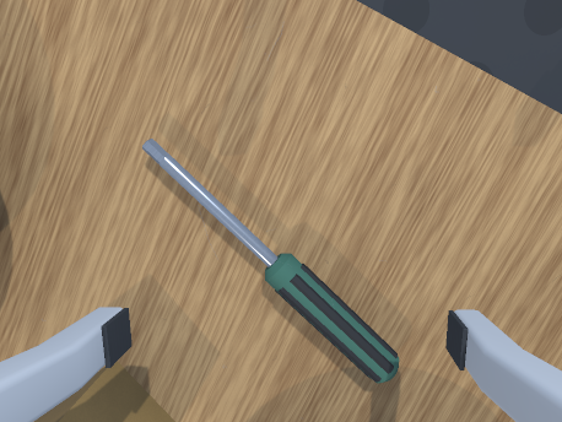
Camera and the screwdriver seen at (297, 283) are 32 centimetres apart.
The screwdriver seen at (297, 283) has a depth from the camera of 32 centimetres.
